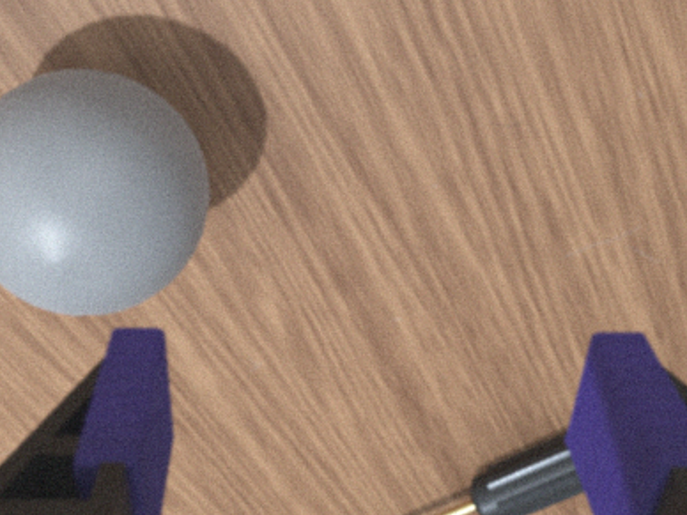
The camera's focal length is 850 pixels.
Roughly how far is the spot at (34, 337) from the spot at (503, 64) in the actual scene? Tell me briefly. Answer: Somewhere around 0.193 m.
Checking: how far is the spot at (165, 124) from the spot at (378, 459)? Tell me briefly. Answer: Close to 0.19 m.
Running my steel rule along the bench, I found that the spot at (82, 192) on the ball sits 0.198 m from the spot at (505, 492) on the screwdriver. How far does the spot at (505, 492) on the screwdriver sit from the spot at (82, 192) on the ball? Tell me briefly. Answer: From what you told me, 0.198 m.
